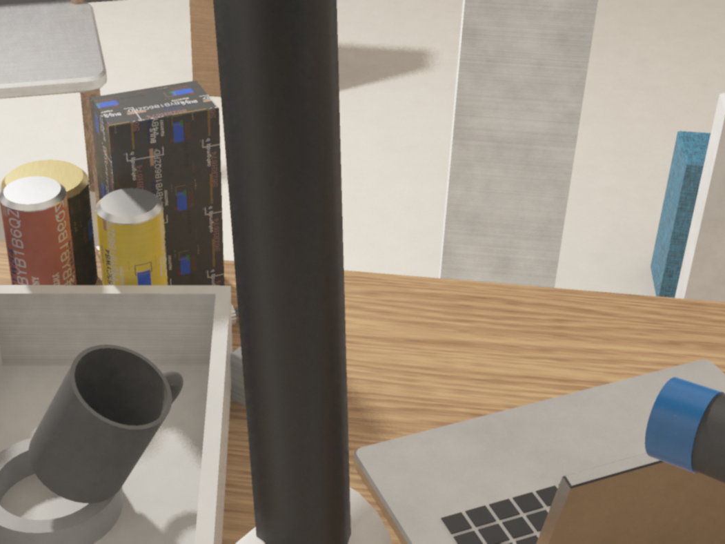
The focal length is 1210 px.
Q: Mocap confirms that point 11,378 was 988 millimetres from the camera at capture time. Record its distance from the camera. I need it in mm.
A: No need to estimate: it's 988 millimetres.
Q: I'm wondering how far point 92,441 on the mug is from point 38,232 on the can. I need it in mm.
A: Straight line: 251 millimetres.
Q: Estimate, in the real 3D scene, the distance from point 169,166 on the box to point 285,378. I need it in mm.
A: I get 509 millimetres.
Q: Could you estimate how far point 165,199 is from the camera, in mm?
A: The camera is 1032 millimetres from point 165,199.
